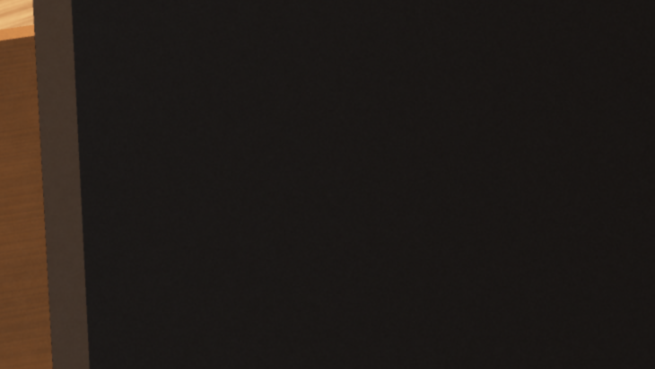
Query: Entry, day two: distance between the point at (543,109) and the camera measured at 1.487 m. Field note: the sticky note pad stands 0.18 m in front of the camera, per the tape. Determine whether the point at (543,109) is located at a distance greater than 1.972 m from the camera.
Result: No
